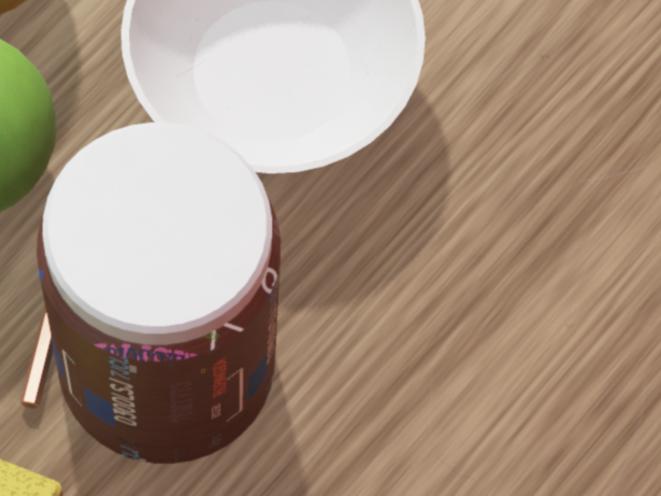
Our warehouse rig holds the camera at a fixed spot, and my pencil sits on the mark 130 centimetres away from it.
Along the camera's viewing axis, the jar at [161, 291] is 83.2 centimetres out.
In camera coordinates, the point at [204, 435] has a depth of 92.8 centimetres.
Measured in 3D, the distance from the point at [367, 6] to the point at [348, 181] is 7.5 centimetres.
